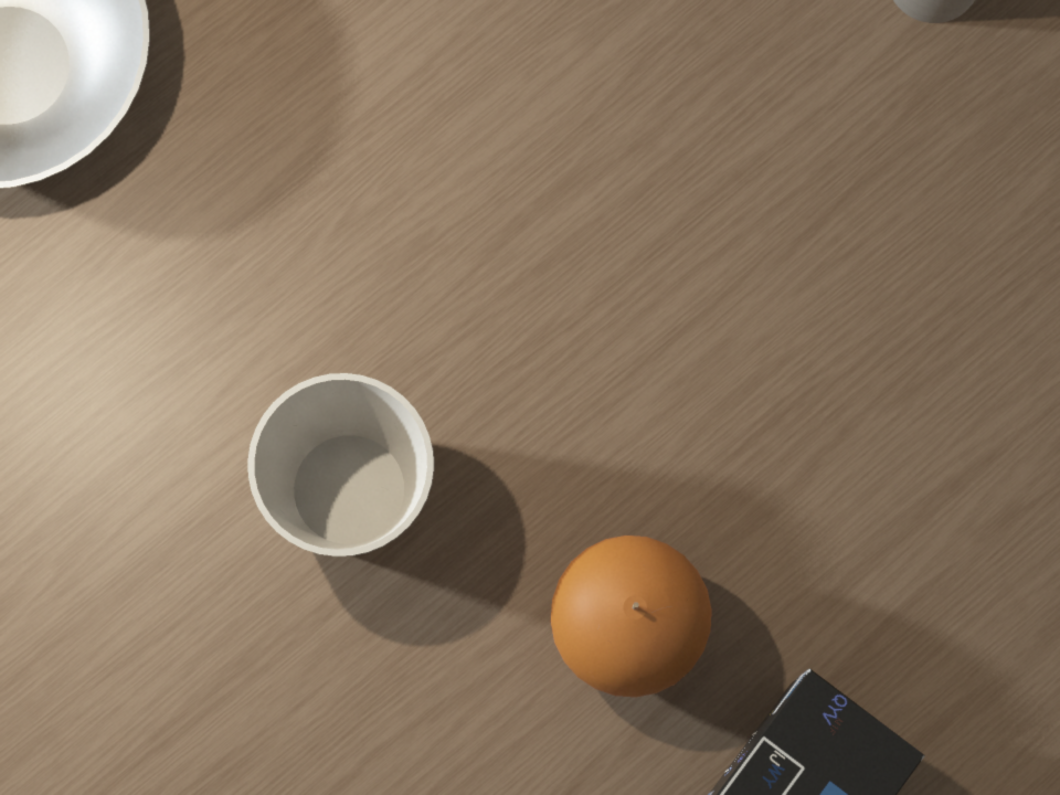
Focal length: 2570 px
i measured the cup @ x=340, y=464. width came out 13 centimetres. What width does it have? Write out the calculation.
True size = 13.0 cm (as stated)
There's nothing to calculate: the width is 13.0 cm.
